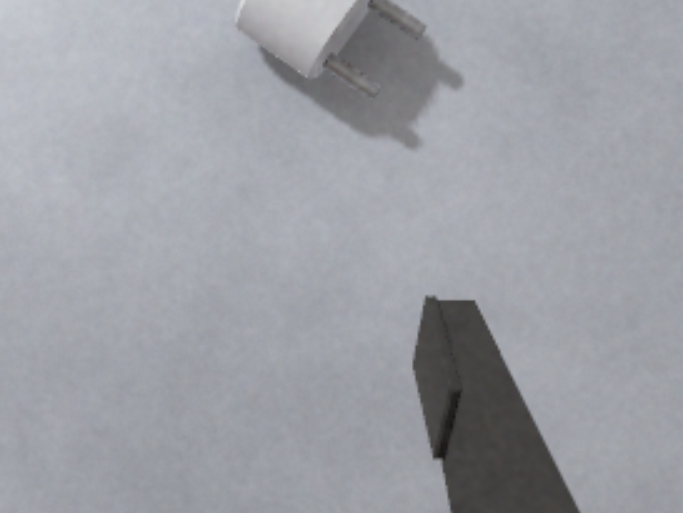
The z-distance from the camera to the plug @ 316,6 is 187 millimetres.
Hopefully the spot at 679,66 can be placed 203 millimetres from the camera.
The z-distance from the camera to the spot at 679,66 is 221 millimetres.
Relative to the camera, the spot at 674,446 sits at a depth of 216 millimetres.
